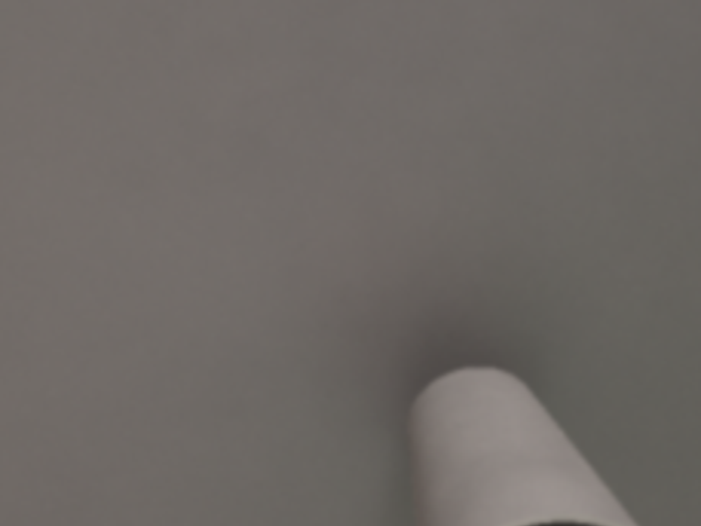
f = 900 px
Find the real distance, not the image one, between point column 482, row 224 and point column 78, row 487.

20.7 cm or so.

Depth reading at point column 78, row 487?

38.3 cm.

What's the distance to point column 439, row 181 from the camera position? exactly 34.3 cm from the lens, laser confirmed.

From what you told me, 34.3 cm.

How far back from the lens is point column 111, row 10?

The depth is 30.3 cm.

